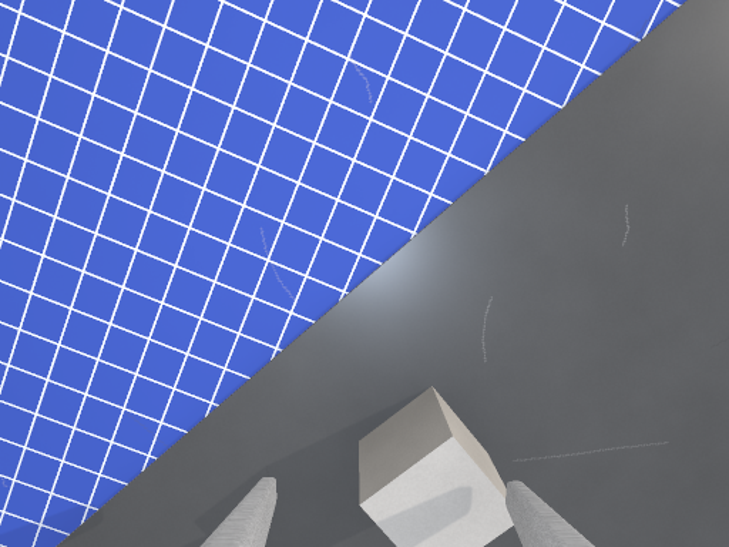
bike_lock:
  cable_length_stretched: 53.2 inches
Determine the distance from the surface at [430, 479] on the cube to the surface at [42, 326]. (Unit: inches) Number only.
5.6
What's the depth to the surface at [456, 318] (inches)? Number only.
6
